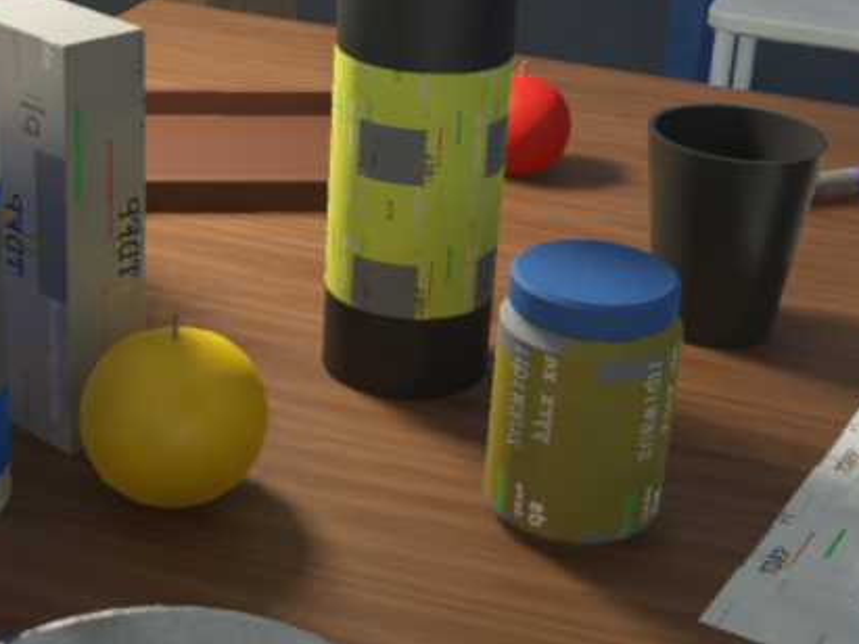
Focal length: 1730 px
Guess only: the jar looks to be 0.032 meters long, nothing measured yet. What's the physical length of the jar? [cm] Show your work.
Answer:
Distance ≈ 65.8 cm
Edges: (563, 545), (601, 240)
Apparent size = √((601 - 563)² + (545 - 240)²) = 307 px
True size = distance · apparent size / focal length = 65.8 · 307 / 1730 = 11.7 cm
